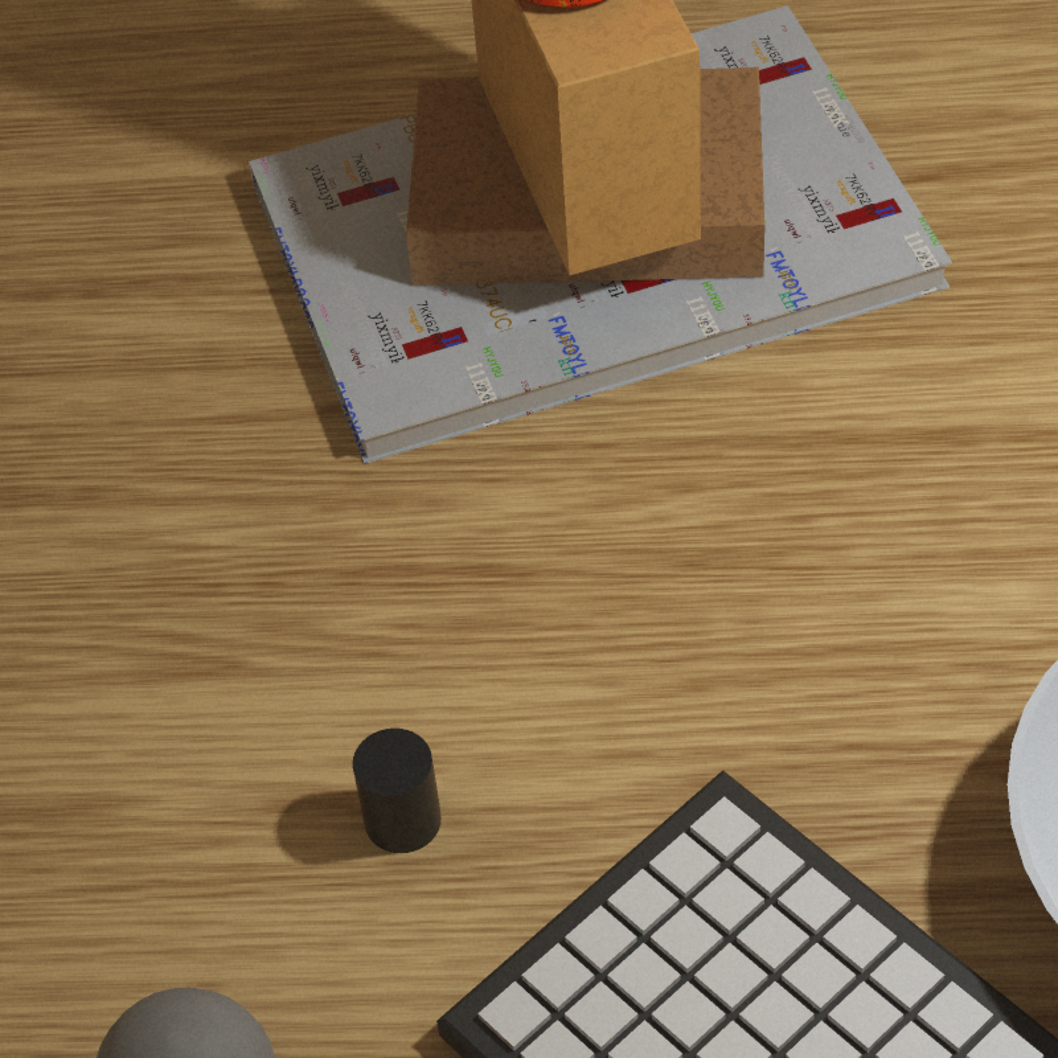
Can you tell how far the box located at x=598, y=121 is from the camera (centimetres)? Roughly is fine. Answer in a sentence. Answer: The z-distance from the camera to the box located at x=598, y=121 is 89 cm.
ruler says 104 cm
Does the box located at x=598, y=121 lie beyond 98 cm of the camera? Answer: yes
